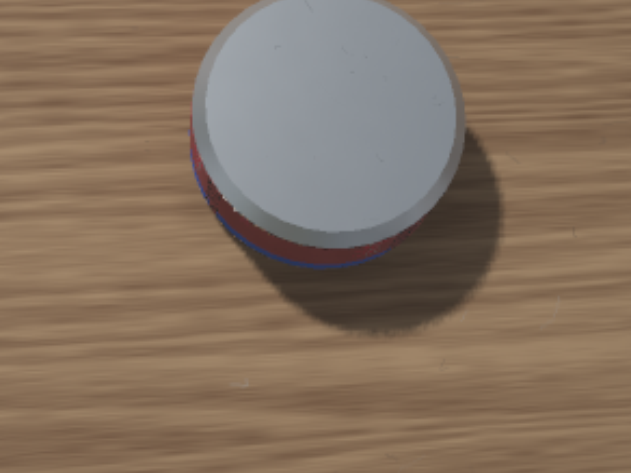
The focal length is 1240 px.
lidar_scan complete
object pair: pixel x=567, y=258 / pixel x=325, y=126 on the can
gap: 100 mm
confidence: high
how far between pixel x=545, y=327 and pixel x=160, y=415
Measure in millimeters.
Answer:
132 mm
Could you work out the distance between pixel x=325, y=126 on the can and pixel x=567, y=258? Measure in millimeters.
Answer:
100 mm
